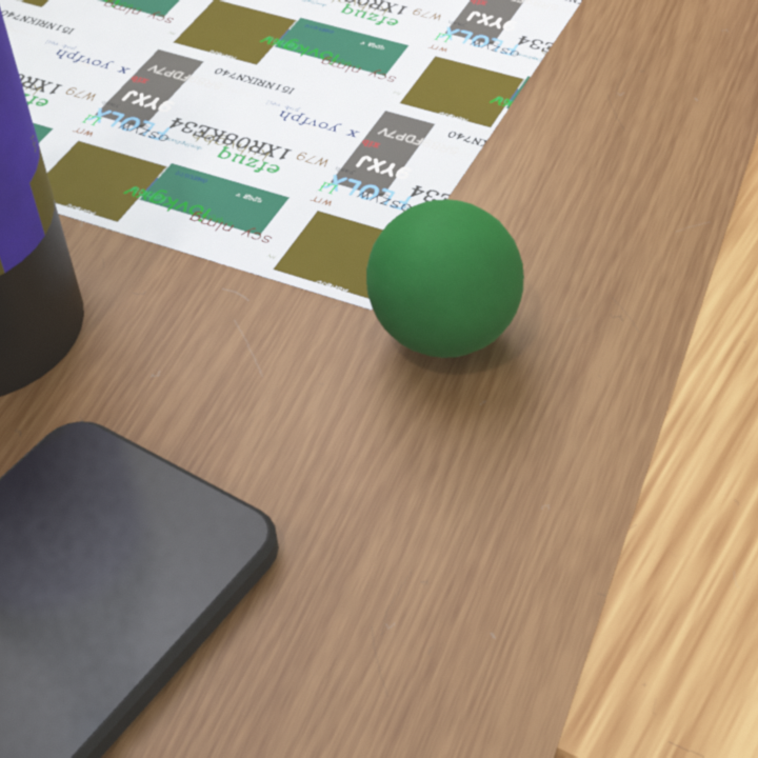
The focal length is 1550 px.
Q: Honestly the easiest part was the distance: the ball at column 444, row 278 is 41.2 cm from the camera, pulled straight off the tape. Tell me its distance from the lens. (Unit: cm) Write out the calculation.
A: Depth = 41.2 cm (as stated)
So the depth is 41.2 cm.
